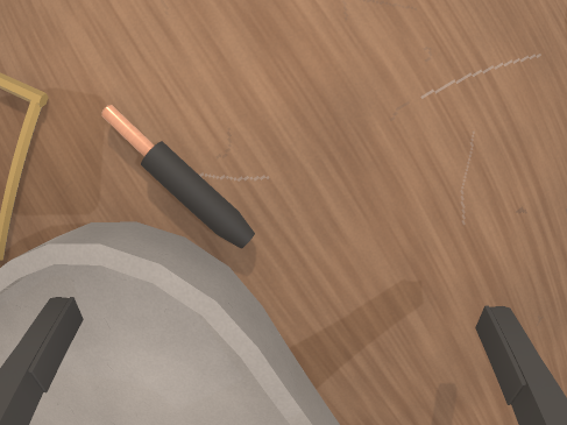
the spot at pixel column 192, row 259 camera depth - 9.5cm.
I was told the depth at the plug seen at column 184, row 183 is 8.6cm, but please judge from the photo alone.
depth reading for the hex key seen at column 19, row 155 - 9.5cm.
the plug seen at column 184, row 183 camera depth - 9.3cm.
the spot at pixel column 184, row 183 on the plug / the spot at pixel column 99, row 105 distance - 3.5cm.
